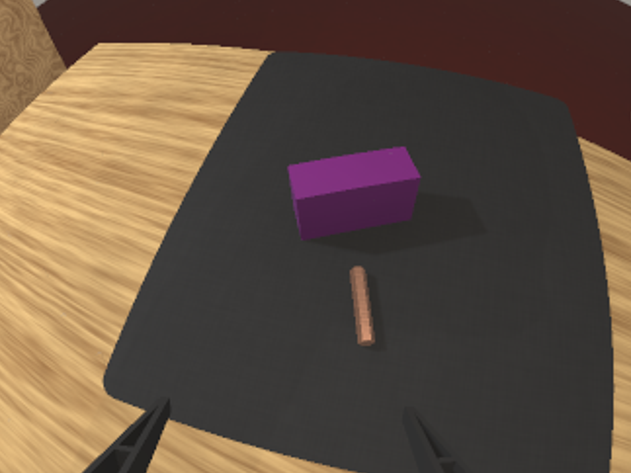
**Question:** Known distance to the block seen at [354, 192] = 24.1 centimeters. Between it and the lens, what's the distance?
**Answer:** 24.1 centimeters

